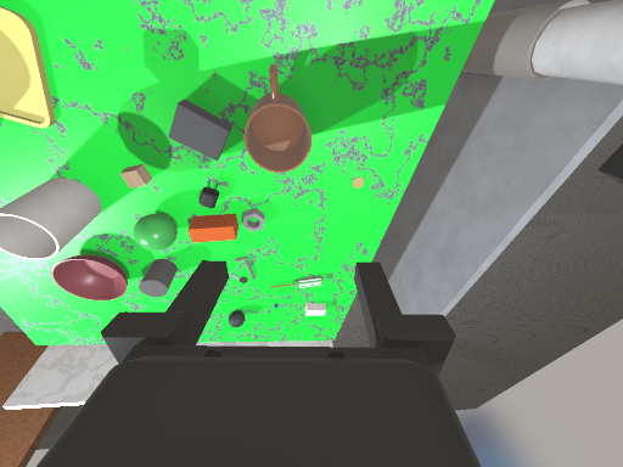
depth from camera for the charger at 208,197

~40.9 centimeters.

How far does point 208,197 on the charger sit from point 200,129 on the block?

~11.3 centimeters.

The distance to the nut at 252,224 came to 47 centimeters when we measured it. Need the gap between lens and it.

47 centimeters.

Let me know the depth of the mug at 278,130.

~37.5 centimeters.

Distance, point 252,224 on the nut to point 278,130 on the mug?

~18.4 centimeters.

